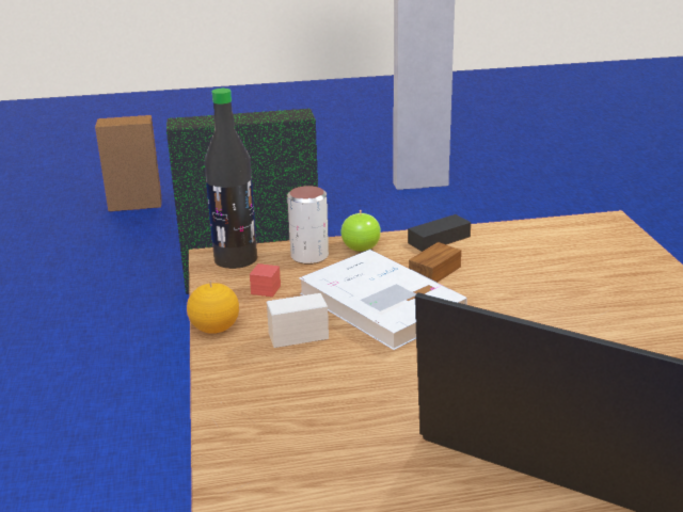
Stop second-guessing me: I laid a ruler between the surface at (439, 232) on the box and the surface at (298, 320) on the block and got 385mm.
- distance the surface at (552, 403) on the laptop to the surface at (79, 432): 1896mm
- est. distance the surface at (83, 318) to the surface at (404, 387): 2176mm
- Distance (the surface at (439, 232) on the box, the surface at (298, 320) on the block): 385mm
